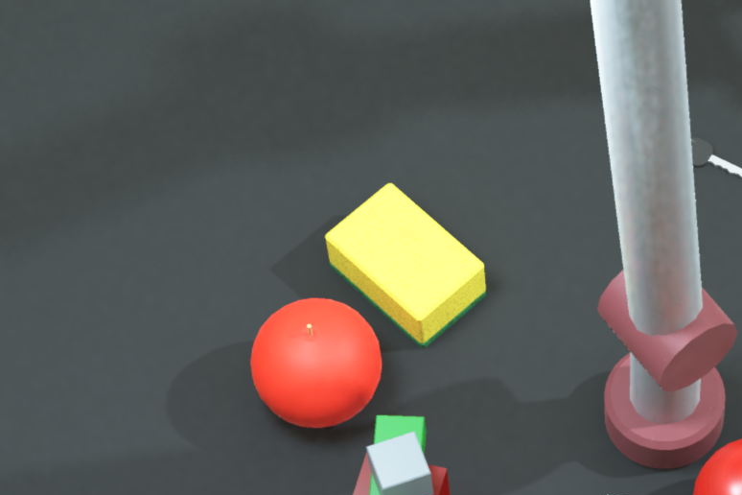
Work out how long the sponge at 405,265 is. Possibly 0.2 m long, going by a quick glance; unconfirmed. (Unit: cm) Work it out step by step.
Distance ≈ 184.7 cm
Edge pixels: (349, 214), (462, 315)
Apparent span = sqrt((462 - 349)^2 + (315 - 214)^2) = 152 px
Focal length ≈ 2800 px
Physical span = distance * apparent span / focal length = 184.7 * 152 / 2800 = 10.0 cm
